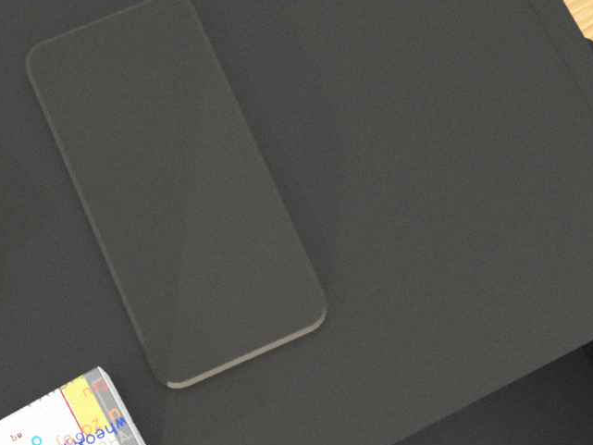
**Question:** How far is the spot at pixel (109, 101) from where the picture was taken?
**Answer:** 51.4 cm.

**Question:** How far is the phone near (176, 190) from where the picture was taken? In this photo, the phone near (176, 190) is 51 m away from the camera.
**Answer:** It looks closer to 50.8 cm, so I'd double-check that 51 m.

